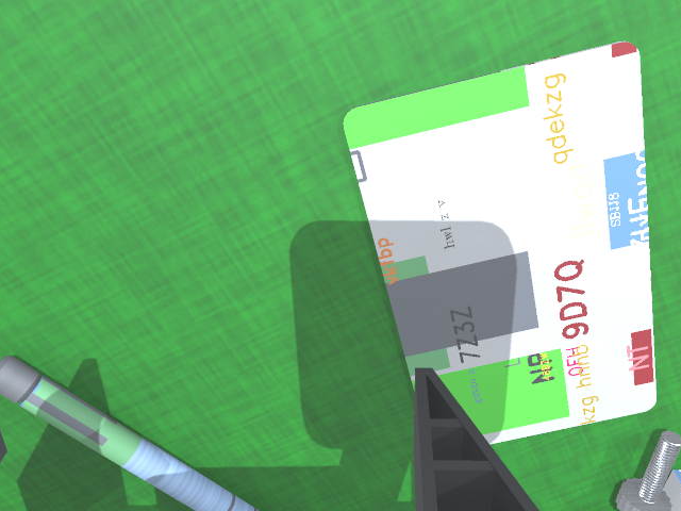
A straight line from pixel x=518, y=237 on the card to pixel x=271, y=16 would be 6 cm long.
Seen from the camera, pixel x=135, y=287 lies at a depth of 14 cm.
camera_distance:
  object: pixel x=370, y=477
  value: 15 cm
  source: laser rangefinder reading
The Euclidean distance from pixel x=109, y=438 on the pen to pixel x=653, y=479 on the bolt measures 12 cm.
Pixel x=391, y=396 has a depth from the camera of 14 cm.
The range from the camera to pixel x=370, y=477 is 15 cm.
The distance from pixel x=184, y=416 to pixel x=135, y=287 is 3 cm.
